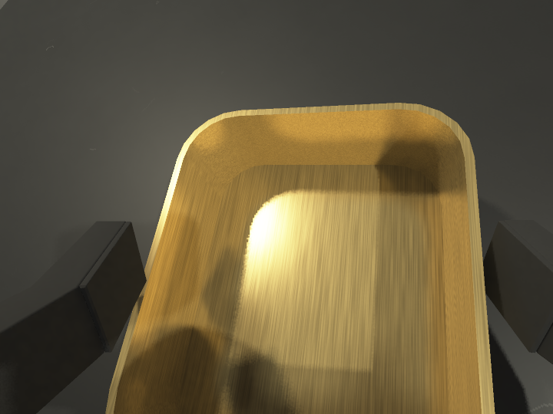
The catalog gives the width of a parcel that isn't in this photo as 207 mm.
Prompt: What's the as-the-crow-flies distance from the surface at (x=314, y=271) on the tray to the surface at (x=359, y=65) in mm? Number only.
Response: 113

